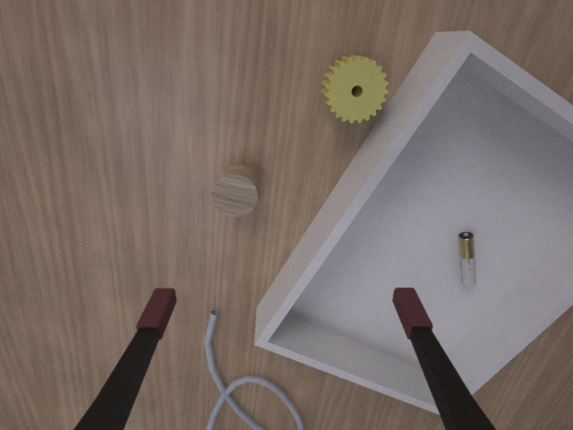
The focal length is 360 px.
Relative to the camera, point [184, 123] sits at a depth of 22.9 cm.
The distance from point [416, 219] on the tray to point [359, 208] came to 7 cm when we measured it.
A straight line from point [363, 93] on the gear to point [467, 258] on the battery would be 14.9 cm long.
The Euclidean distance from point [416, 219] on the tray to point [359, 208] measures 7 cm.
